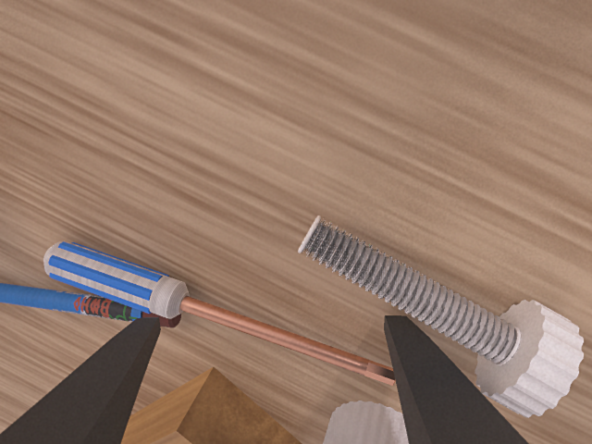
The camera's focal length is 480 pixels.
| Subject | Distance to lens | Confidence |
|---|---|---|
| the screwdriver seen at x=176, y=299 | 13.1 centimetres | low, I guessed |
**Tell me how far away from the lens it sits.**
16.9 centimetres

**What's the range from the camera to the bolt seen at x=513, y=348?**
12.5 centimetres

